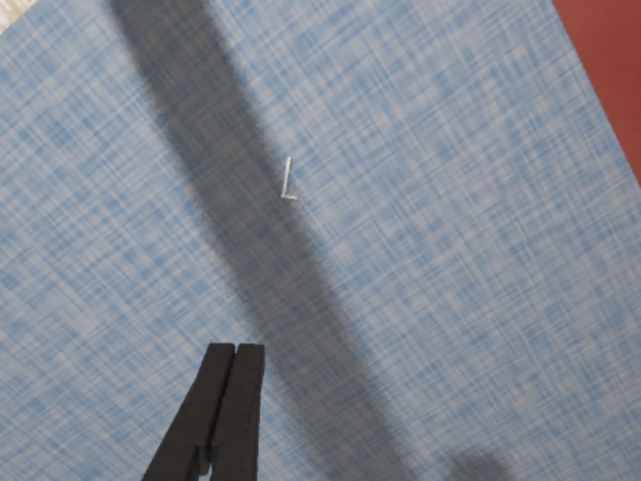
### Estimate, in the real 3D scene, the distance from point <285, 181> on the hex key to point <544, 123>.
22.4 cm

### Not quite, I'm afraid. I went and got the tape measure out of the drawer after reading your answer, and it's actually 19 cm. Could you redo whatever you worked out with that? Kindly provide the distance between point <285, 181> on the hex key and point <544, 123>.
19 cm

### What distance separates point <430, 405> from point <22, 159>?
37.7 cm

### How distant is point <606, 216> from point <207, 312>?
32.1 cm

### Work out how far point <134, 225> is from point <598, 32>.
67.7 cm

